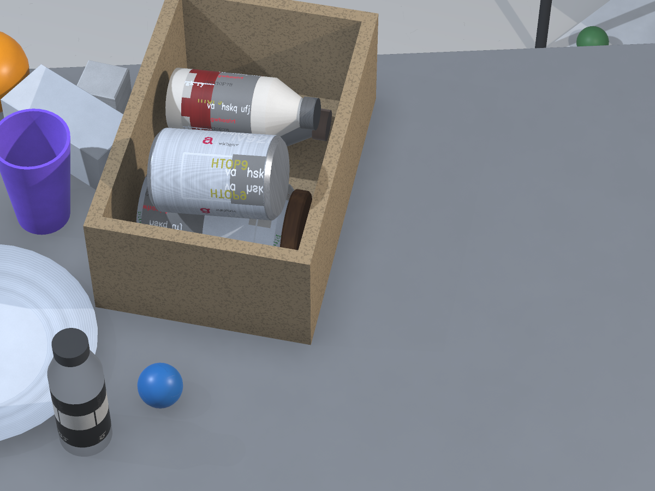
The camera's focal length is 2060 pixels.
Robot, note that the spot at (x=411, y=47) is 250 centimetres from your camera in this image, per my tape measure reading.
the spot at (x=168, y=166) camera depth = 134 centimetres
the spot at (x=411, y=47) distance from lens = 250 centimetres
